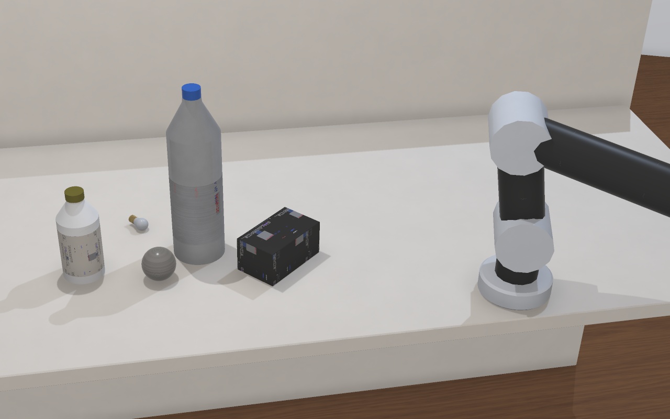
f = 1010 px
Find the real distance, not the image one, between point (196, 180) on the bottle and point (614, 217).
About 0.79 meters

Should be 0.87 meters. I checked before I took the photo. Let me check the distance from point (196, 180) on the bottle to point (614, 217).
0.87 meters

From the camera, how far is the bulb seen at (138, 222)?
About 1.95 meters

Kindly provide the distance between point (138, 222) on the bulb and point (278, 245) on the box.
About 0.31 meters

